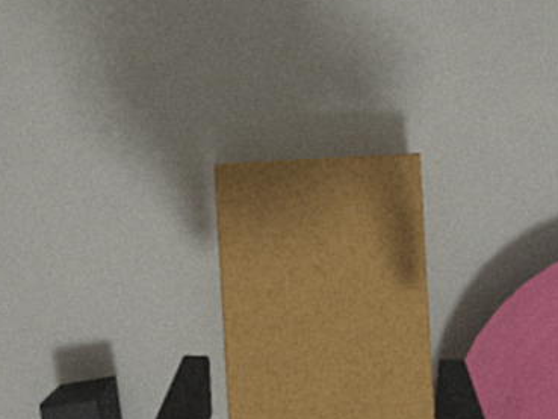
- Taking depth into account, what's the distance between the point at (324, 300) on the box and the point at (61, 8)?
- Between the point at (324, 300) on the box and the point at (61, 8), the distance is 133 mm.
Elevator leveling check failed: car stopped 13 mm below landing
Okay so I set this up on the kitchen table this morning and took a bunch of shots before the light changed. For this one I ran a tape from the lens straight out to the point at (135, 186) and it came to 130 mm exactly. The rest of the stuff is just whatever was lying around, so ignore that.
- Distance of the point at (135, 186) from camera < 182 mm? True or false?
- true
